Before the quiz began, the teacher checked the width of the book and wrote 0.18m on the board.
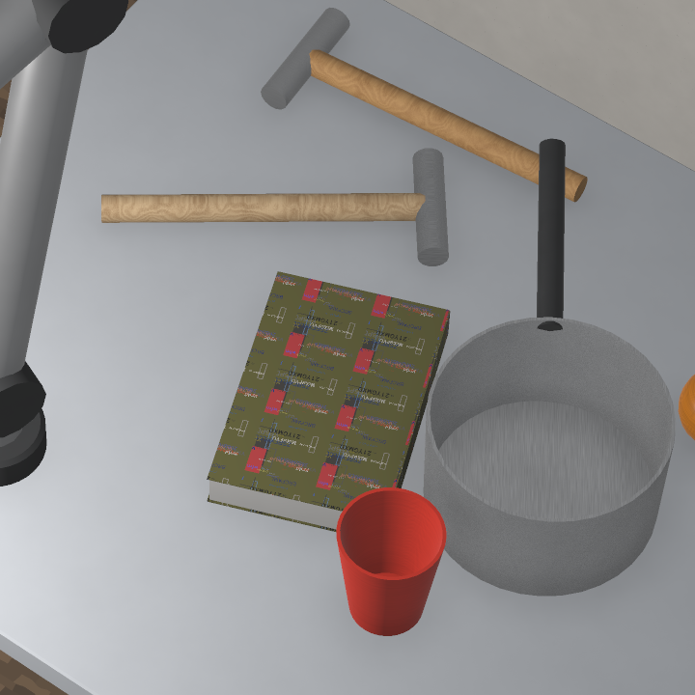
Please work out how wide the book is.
0.18m.

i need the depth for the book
3.56m.

